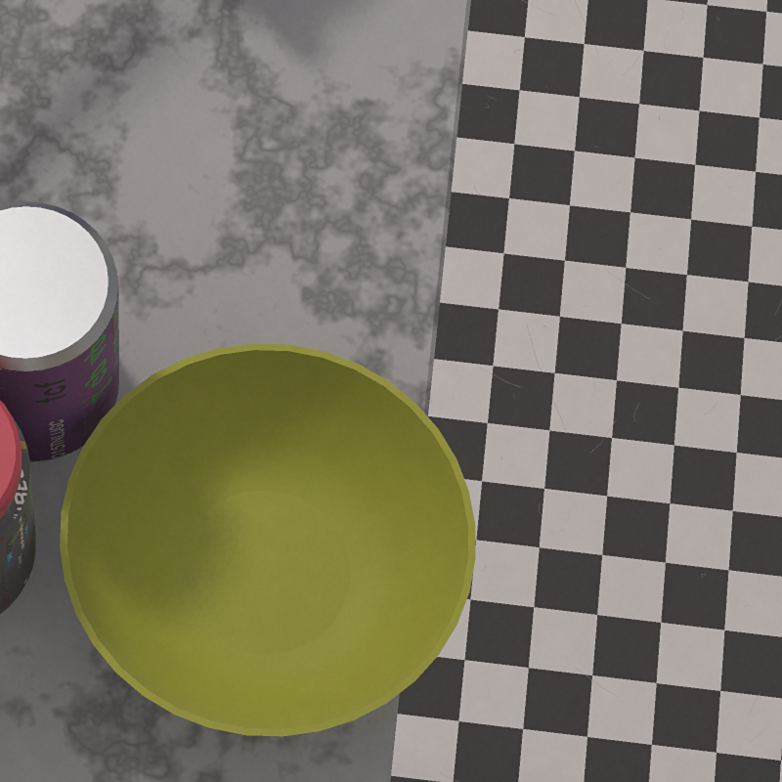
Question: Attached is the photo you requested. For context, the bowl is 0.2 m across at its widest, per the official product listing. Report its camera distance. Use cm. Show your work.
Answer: Actual span: about 20.0 cm, as given
Edge pixels: (60, 539), (474, 539)
Span in the image = 474 - 60 = 414 px
Focal length: about 3500 px
Distance from the camera = focal length * actual span / span in the image = 3500 * 20.0 / 414 = 169.1 cm
